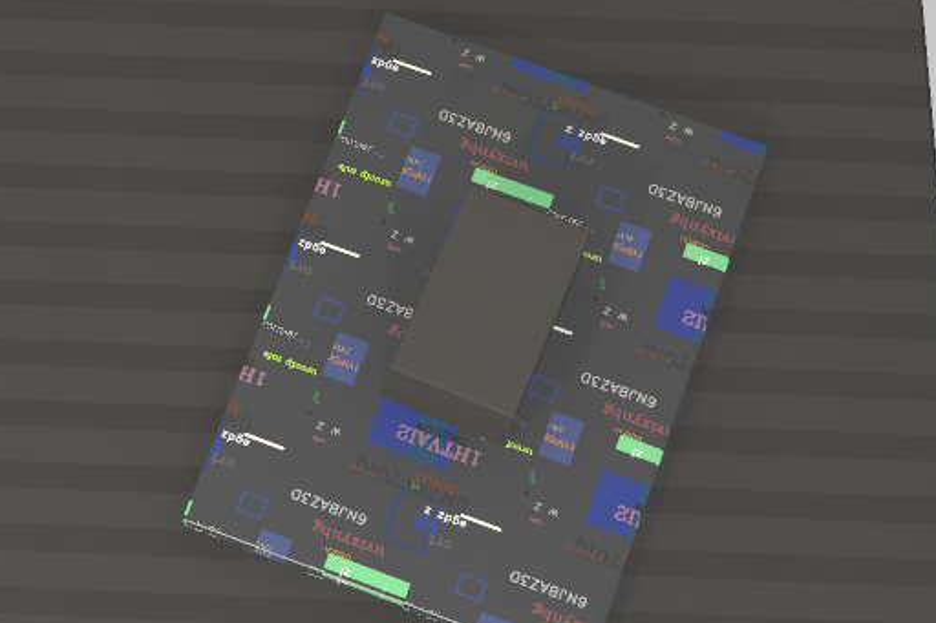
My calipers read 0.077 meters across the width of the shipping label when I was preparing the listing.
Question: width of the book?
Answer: 0.16 meters

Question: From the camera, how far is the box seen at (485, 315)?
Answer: 1.33 meters

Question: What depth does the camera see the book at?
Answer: 1.35 meters

